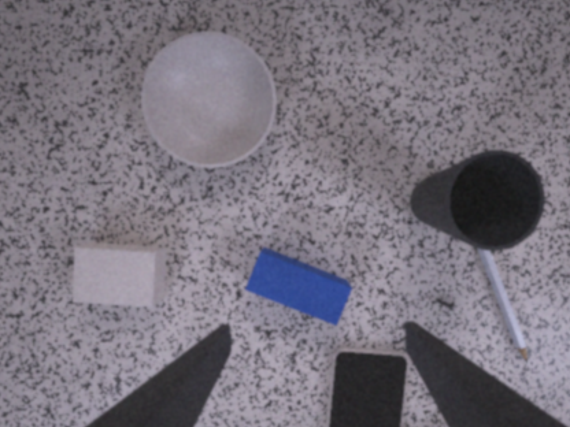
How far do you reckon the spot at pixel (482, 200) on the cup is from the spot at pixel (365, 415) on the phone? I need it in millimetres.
About 225 mm, straight-line.
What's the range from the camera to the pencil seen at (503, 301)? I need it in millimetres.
Estimated at 297 mm.
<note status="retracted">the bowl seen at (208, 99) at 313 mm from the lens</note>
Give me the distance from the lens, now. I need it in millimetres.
It's about 308 mm away.
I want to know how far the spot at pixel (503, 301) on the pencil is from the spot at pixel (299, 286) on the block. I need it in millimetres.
Estimated: 194 mm.
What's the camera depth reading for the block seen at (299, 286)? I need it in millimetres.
The block seen at (299, 286) sits about 282 mm away.
